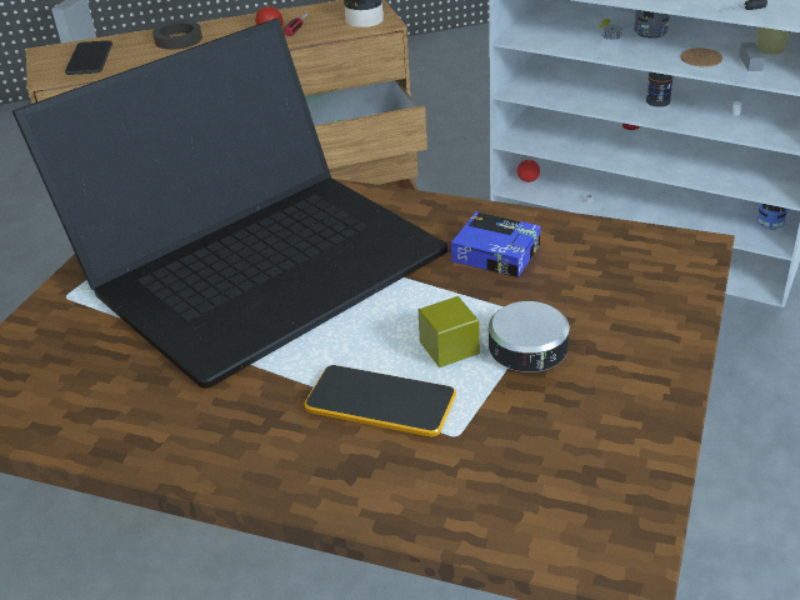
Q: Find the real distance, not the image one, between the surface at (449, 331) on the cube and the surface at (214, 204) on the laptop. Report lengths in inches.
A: 15.6
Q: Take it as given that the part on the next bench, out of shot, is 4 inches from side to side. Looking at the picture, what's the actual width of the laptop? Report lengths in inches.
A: 13.8
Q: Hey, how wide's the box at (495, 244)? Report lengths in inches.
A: 3.6
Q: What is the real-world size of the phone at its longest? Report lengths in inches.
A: 5.6
